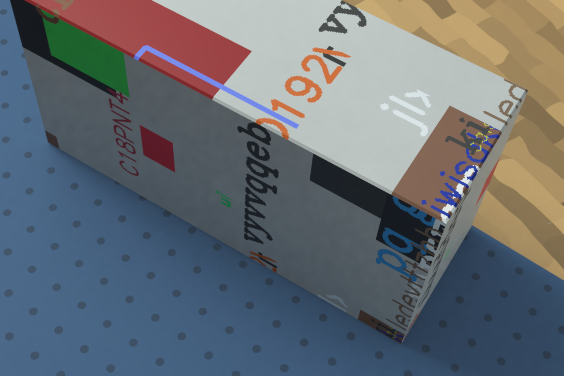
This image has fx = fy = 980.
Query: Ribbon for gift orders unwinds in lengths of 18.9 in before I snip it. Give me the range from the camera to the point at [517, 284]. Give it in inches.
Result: 15.4
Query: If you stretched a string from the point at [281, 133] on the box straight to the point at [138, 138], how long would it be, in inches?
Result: 3
